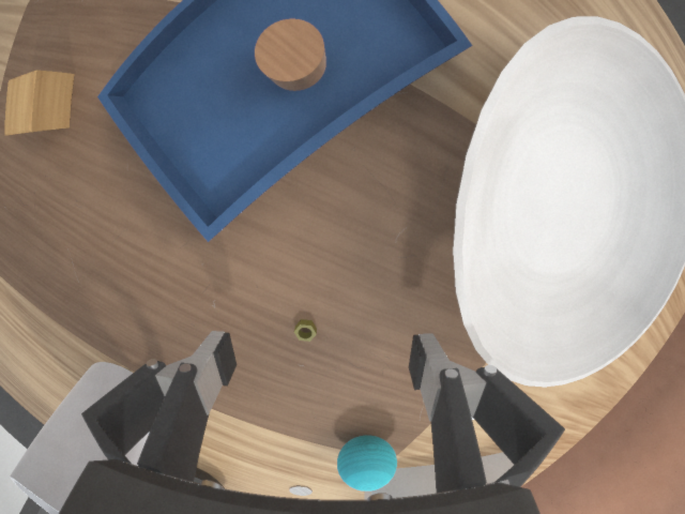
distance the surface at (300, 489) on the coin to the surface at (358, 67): 308 millimeters
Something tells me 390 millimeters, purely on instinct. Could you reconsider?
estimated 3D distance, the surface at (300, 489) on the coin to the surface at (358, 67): 308 millimeters
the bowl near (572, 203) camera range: 123 millimeters
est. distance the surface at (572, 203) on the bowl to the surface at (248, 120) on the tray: 158 millimeters
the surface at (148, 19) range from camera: 91 millimeters
